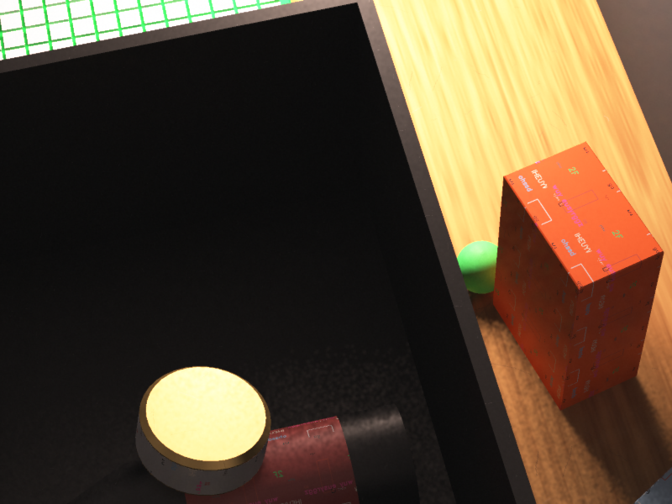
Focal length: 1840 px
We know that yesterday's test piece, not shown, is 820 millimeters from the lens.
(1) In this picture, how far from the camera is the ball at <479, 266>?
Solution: 1333 millimeters
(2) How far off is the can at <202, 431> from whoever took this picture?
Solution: 1169 millimeters
